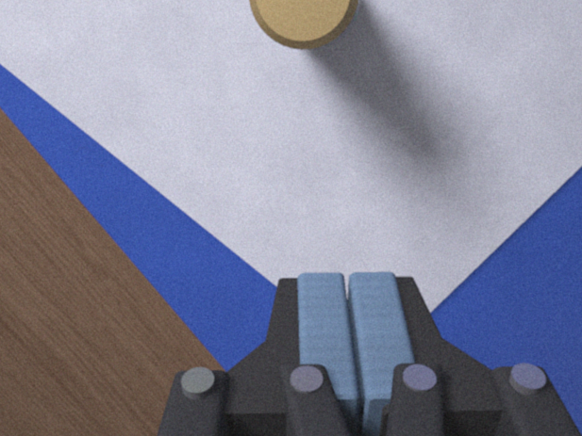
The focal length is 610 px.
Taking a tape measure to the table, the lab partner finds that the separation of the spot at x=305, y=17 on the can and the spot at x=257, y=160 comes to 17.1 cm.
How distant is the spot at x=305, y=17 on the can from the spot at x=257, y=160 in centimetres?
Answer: It comes to 17.1 centimetres.
